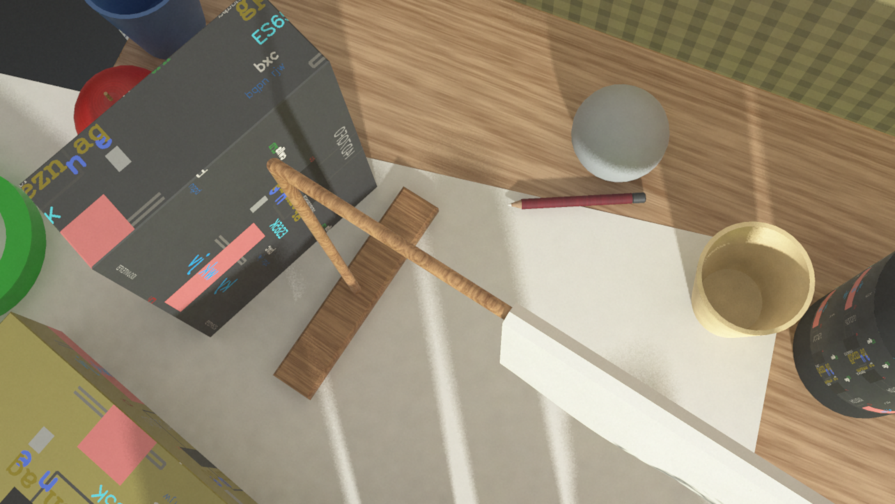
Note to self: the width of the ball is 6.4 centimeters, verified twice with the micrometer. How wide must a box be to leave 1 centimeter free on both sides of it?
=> 8.4 centimeters
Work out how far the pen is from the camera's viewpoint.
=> 71.4 centimeters
